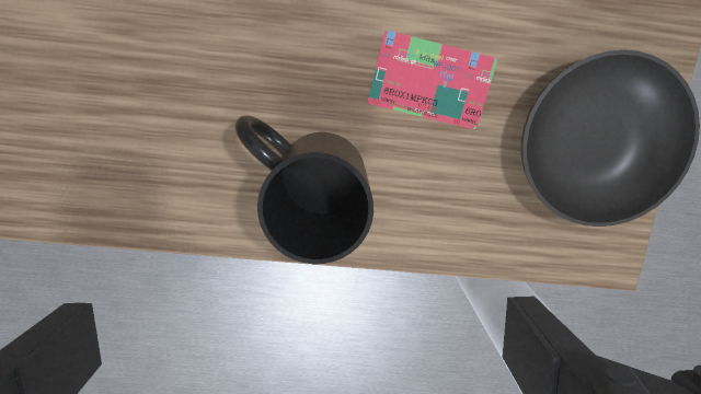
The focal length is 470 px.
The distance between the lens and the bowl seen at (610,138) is 359 mm.
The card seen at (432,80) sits 349 mm from the camera.
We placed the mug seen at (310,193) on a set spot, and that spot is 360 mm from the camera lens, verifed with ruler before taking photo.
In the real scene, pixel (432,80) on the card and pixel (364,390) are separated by 997 mm, point to point.
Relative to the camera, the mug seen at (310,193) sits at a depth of 360 mm.
